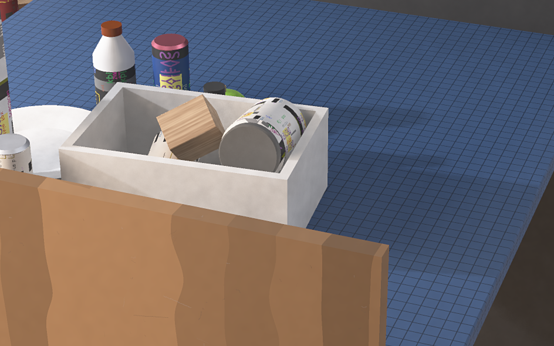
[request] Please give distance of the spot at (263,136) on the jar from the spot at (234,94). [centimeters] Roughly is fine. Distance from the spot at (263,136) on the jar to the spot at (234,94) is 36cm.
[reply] 36cm
